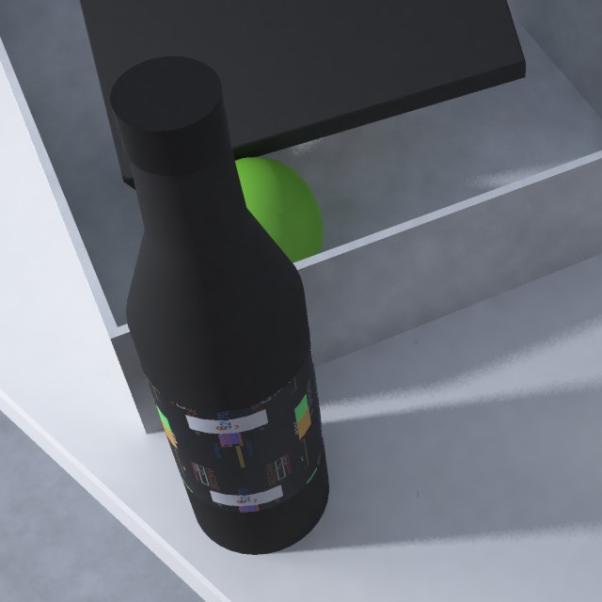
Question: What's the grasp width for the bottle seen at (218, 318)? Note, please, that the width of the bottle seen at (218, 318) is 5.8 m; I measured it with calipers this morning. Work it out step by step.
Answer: 5.8 m can't be right, so I'll go by the picture.
Depth: about 36.2 cm
Endpoints: (130, 333), (299, 275)
Apparent size = sqrt((299 - 130)^2 + (333 - 275)^2) = 179 px
Focal length: about 1090 px
True size = depth * apparent size / focal length = 36.2 * 179 / 1090 = 5.9 cm
